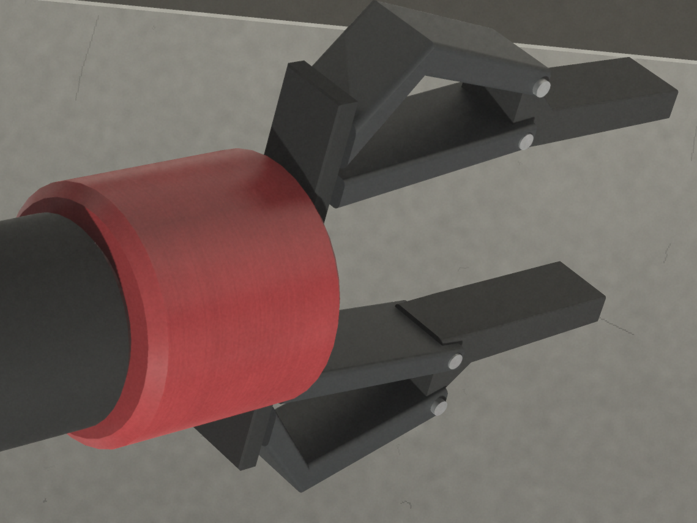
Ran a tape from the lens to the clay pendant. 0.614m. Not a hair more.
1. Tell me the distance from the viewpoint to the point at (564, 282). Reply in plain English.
The camera is 0.707m from the point at (564, 282).
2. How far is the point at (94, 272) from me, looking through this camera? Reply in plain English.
Around 0.555m.
